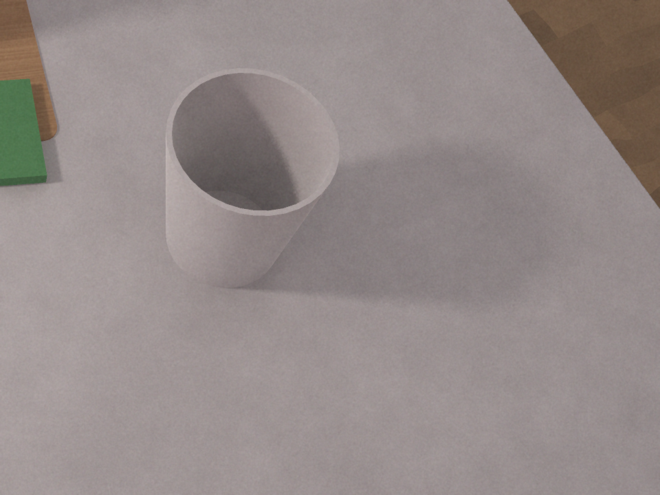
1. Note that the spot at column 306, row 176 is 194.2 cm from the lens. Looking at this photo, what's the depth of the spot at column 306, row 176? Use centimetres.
194.2
